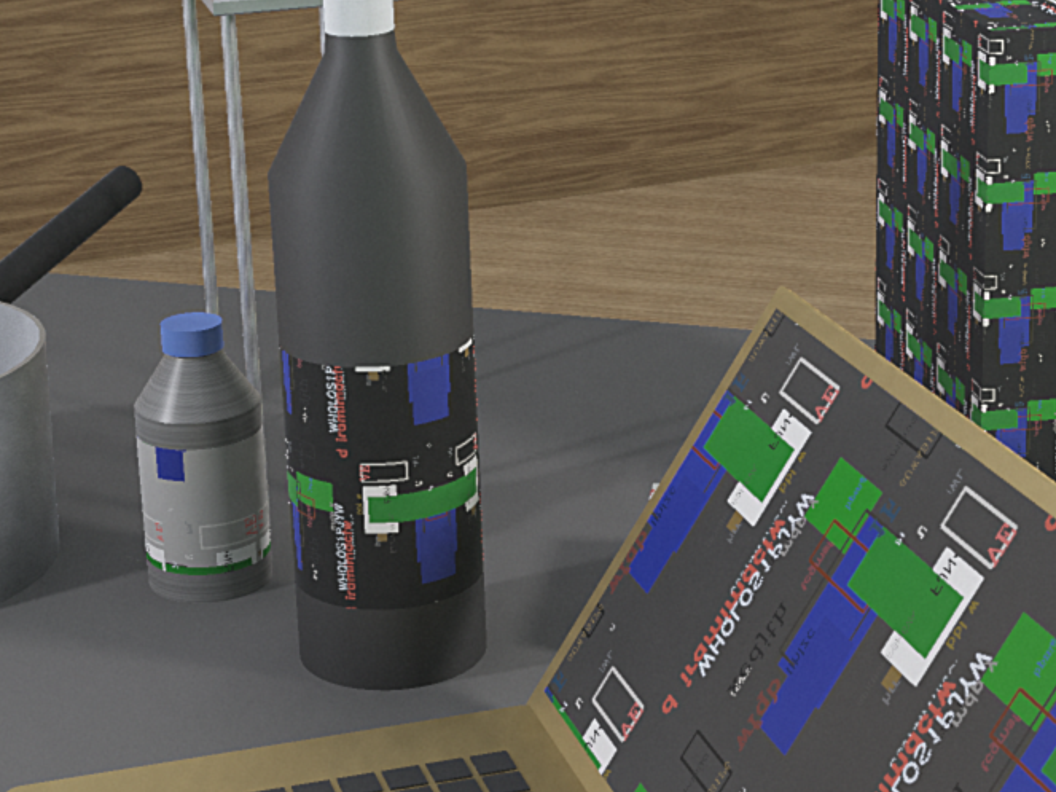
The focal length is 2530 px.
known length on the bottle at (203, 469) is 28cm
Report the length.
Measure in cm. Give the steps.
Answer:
Physical size ≈ 28.0 cm (your figure)
So the length is 28.0 cm.
